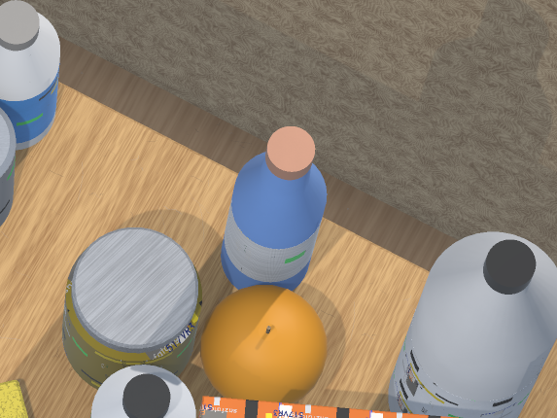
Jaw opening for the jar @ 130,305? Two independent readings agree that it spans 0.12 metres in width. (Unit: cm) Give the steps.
Real size ~ 12.0 cm (given)
Answer: 12.0 cm
